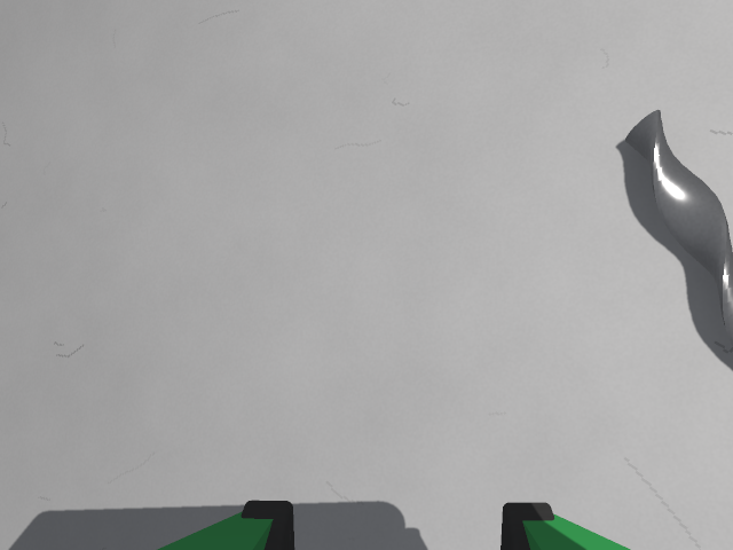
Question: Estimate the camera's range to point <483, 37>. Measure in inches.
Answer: 6.5

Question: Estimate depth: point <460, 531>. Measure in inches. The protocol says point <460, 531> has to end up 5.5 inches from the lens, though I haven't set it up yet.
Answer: 5.8

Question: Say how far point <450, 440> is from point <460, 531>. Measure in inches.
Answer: 0.7

